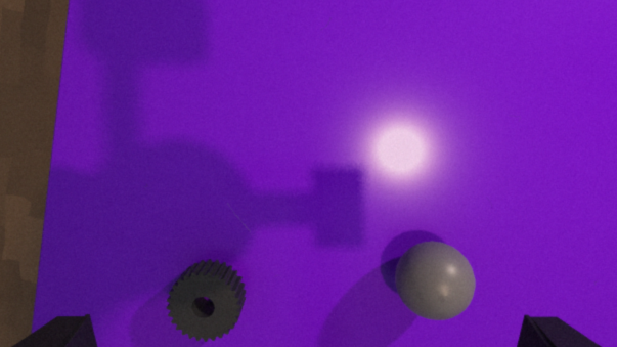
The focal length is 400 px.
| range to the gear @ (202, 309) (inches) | 9 |
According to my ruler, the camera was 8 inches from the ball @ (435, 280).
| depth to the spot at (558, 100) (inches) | 9 |
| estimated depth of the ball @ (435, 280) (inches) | 8 |
